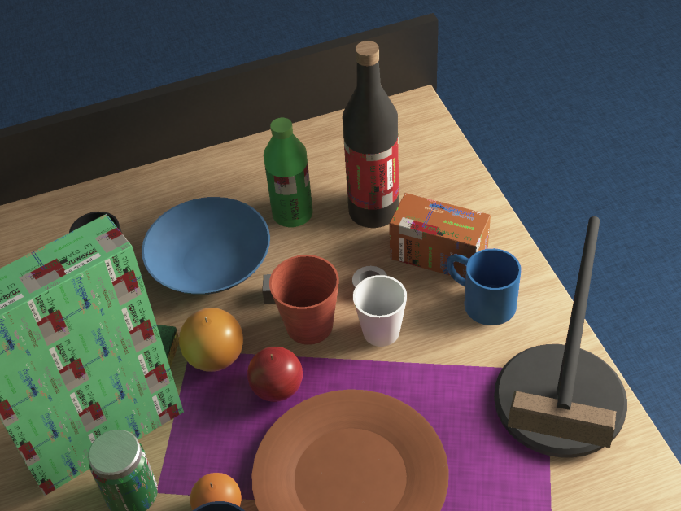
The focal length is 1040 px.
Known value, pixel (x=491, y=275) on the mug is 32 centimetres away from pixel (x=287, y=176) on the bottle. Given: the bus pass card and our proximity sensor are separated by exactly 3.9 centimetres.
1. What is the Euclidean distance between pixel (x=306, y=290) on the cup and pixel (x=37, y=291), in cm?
Roughly 45 cm.
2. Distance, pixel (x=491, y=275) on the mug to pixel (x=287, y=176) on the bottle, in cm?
32 cm.
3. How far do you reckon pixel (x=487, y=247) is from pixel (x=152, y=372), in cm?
Roughly 52.7 cm.
